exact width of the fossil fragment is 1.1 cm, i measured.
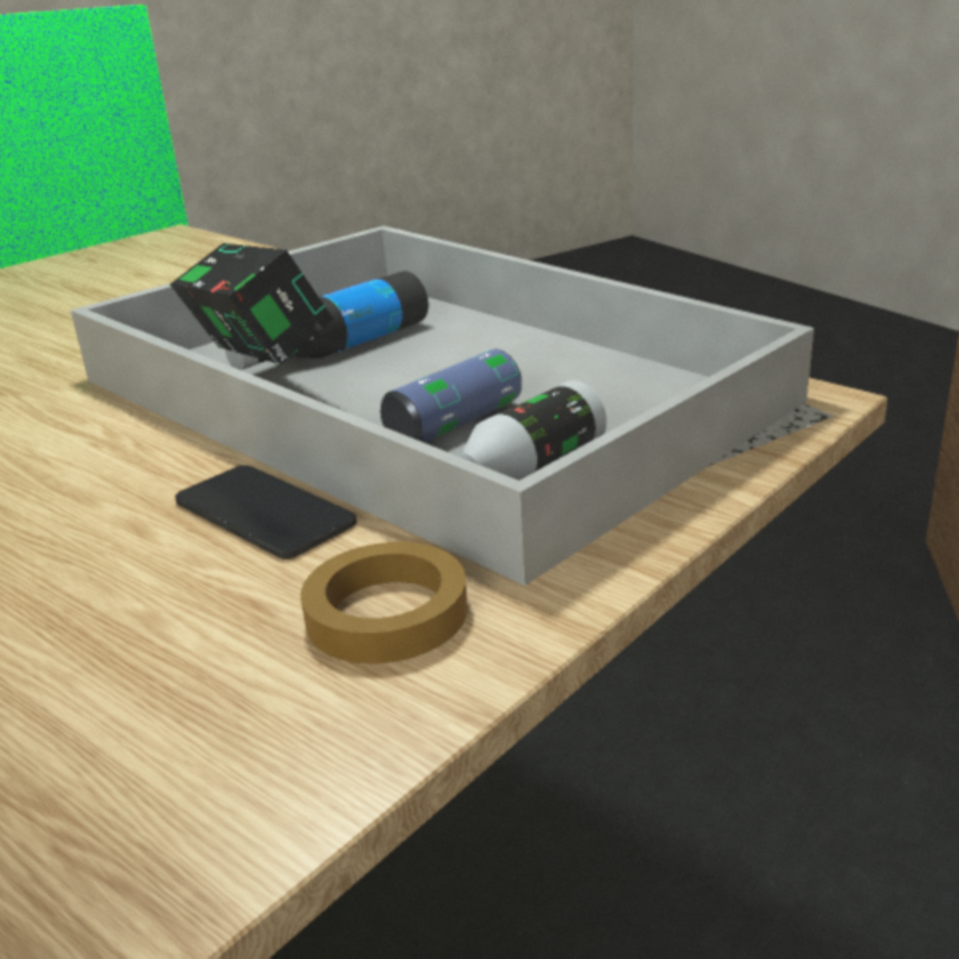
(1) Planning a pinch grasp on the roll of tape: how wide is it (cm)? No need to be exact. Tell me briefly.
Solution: Approximately 10 cm.
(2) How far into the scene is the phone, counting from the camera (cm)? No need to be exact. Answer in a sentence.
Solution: That's 82 cm.
